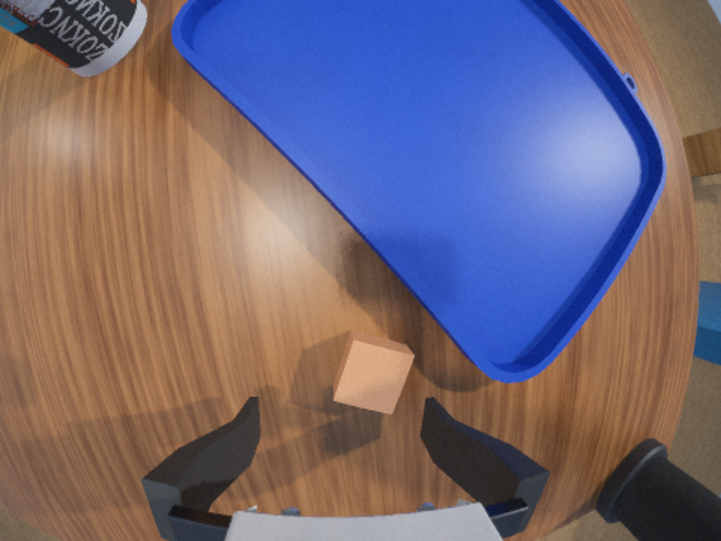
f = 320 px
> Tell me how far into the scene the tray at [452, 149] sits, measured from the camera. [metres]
About 0.152 meters.
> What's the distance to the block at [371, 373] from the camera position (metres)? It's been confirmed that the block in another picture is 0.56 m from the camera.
About 0.14 meters.
